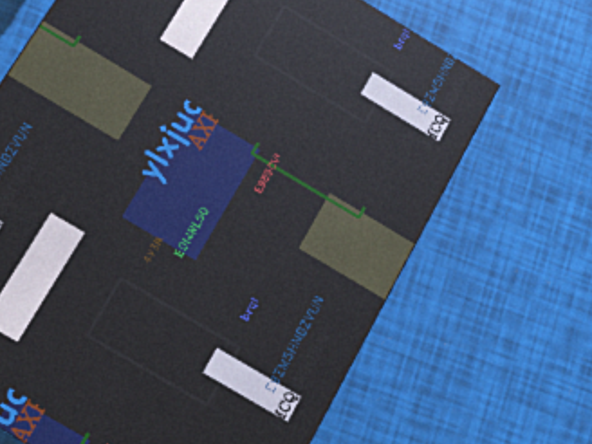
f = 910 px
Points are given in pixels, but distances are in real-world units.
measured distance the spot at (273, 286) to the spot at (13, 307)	8.5 cm
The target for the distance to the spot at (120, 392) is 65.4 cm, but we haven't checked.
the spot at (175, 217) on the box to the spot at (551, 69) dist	17.4 cm
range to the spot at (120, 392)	28.3 cm
